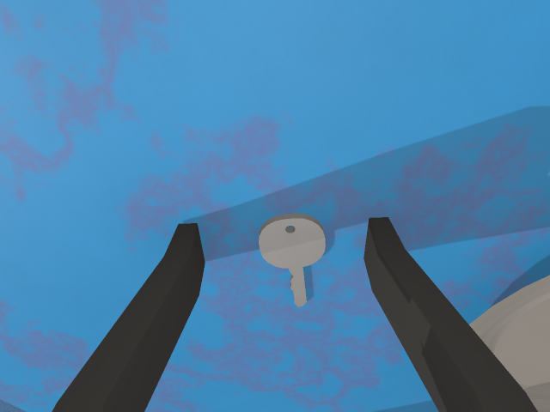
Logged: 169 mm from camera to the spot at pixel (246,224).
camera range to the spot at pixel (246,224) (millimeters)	169
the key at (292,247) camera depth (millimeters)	172
